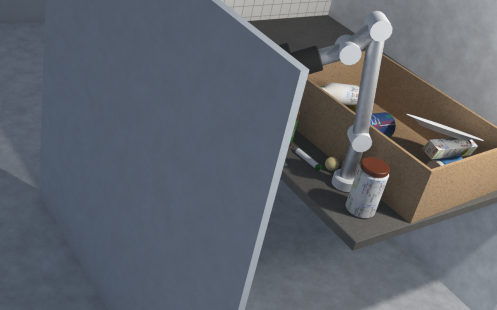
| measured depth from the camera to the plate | 1.89 meters. |
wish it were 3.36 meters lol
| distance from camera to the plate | 1.89 meters. |
